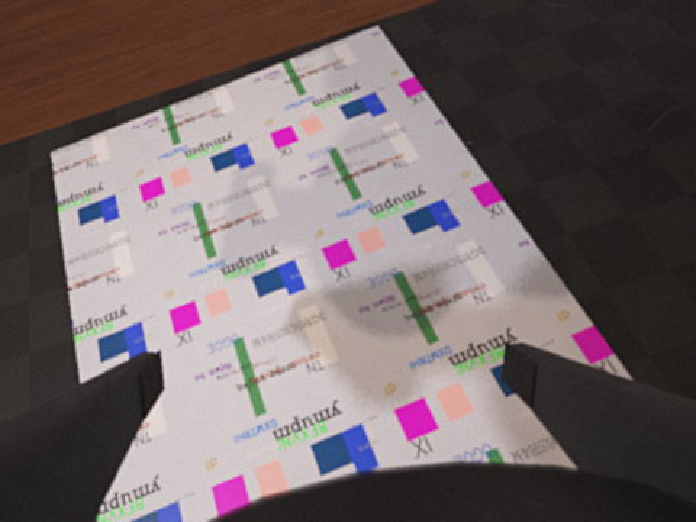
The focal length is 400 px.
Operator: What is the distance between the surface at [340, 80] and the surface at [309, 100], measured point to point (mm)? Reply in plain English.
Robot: 22 millimetres or so.
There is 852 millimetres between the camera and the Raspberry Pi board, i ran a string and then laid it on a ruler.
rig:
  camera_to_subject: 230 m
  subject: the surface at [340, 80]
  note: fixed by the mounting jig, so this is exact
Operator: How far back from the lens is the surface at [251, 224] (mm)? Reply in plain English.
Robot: 196 millimetres, roughly.
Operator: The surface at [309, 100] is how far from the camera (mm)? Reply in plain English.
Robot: 226 millimetres from the camera.
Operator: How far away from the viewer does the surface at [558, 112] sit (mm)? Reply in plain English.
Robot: The surface at [558, 112] sits about 216 millimetres away.
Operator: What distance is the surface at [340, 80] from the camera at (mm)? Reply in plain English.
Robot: That 230 m doesn't fit this picture. I'd estimate 231 millimetres.
